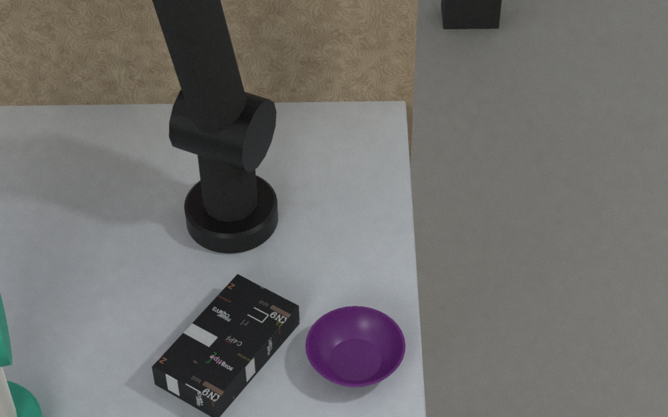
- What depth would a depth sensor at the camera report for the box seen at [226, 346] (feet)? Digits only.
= 4.9
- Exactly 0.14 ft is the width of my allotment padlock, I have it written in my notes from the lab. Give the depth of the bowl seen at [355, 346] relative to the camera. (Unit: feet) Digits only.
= 5
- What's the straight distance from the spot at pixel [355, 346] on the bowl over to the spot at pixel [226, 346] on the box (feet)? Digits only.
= 0.5
